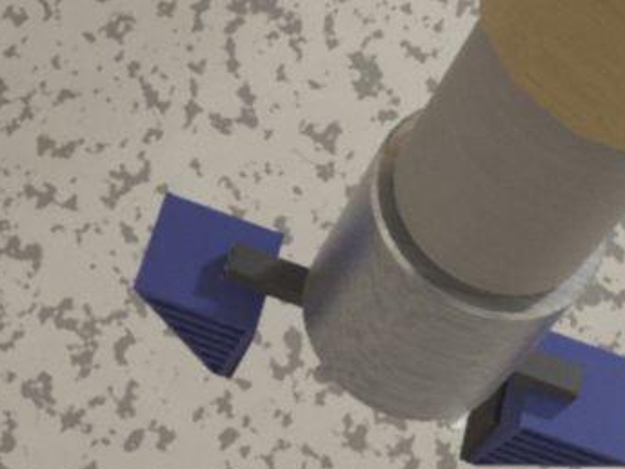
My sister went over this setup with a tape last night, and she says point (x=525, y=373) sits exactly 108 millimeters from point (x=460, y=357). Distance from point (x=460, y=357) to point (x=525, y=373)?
108 millimeters
